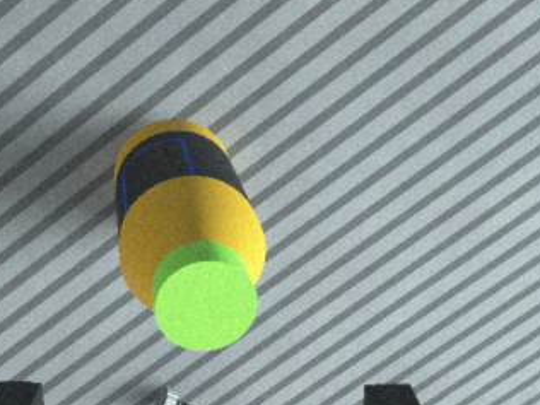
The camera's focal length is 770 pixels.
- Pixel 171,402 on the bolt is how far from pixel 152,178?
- 135 millimetres
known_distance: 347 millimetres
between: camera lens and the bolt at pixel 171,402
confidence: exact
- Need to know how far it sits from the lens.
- 347 millimetres
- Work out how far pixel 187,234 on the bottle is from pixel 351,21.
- 125 millimetres
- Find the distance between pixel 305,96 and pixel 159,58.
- 61 millimetres
